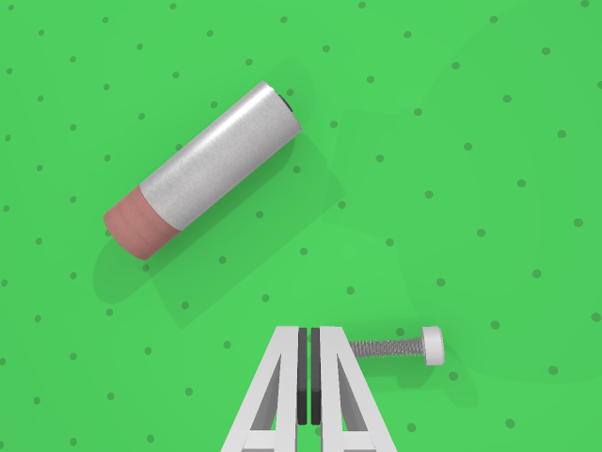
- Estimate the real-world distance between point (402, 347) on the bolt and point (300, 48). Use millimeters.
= 110
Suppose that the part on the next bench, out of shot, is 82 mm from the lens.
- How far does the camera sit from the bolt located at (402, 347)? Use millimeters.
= 143
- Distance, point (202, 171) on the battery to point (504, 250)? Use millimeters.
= 99
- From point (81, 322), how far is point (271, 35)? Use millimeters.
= 126
